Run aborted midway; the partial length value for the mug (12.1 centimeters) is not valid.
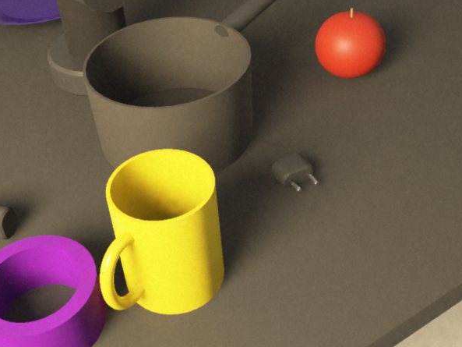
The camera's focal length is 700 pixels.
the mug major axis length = 13.3 centimeters
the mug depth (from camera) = 52.6 centimeters
